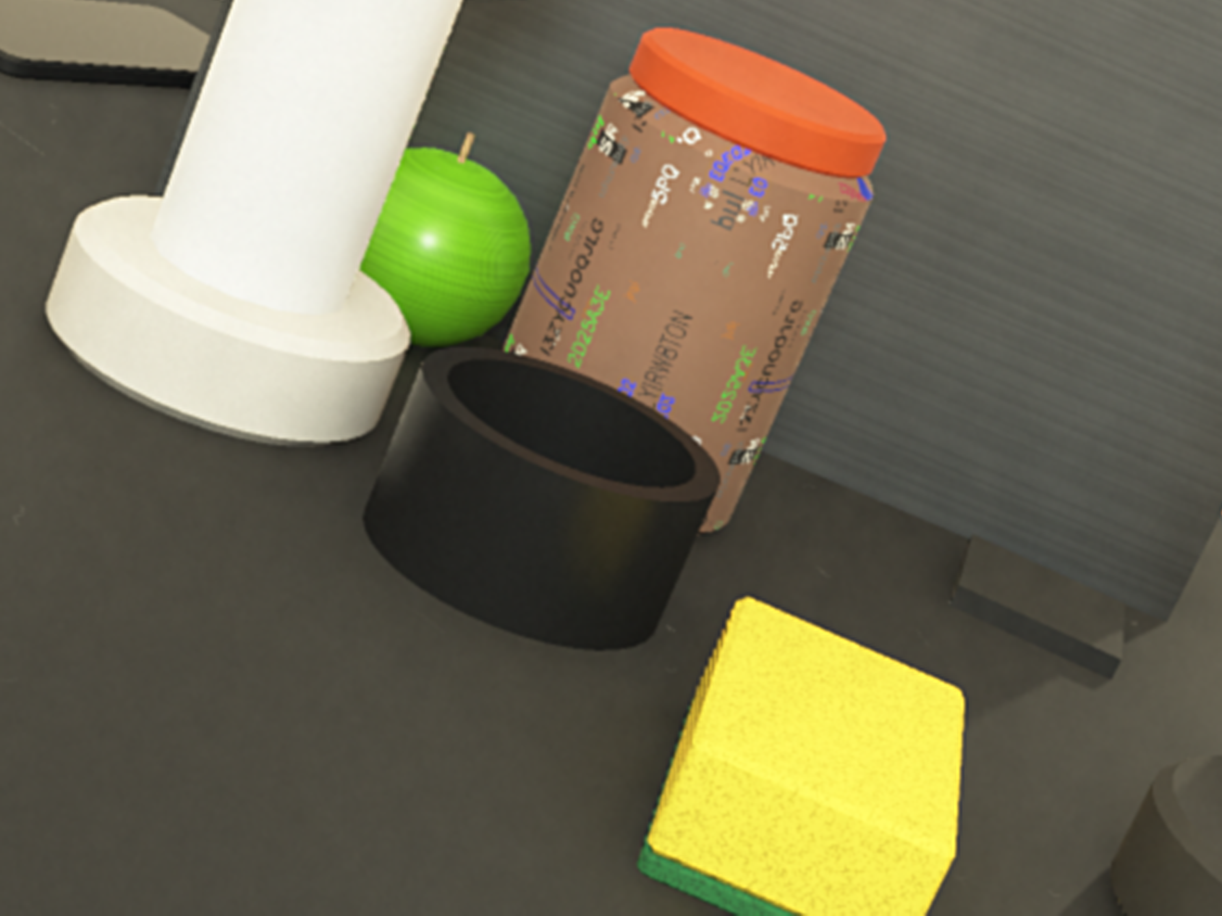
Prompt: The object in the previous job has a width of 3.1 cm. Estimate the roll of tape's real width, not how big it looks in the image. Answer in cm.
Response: 8.8 cm

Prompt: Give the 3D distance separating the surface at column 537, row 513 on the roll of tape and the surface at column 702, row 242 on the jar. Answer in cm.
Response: 11.9 cm

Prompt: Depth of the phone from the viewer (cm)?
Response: 104.3 cm

